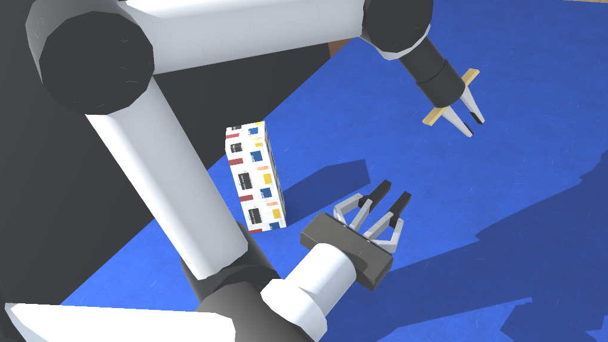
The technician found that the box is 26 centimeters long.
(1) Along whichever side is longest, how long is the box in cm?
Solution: 26
